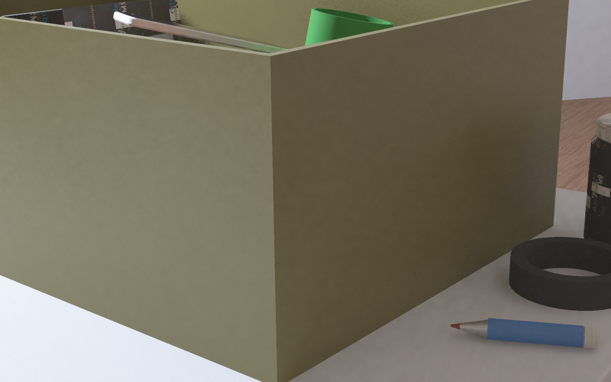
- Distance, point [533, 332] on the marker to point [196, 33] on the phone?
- 0.413 m
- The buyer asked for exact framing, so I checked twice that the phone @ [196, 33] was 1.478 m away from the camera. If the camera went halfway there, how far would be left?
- 0.739 m
